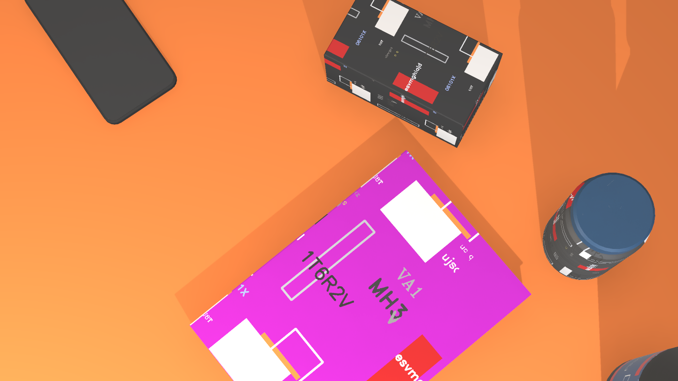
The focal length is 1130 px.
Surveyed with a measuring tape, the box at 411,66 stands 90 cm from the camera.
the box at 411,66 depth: 90 cm
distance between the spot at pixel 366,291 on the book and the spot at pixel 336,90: 18 cm
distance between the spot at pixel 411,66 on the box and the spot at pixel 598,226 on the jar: 20 cm
